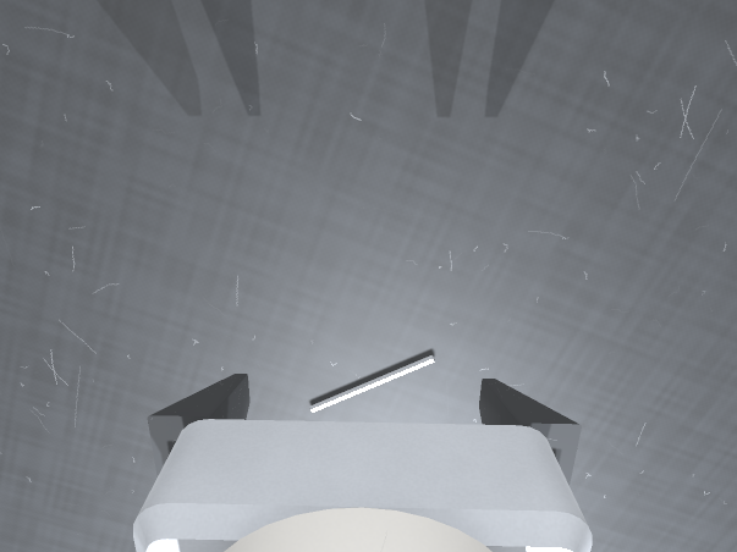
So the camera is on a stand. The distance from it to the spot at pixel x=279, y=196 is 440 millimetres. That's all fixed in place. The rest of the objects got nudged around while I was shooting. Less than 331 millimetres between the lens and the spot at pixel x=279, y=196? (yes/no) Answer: no
